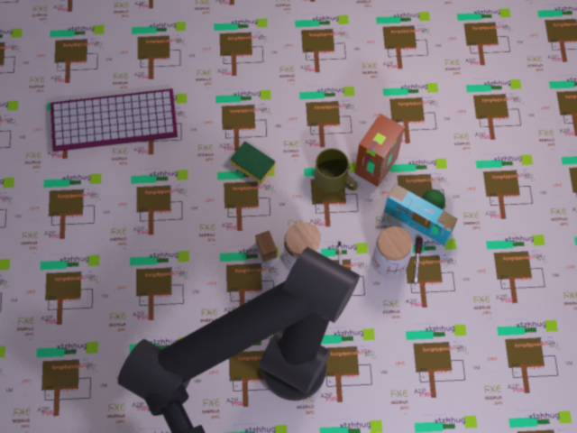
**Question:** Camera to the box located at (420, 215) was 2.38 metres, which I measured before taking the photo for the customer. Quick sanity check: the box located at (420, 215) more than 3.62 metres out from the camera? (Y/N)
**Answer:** N

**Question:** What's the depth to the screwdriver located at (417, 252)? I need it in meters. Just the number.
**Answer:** 2.43

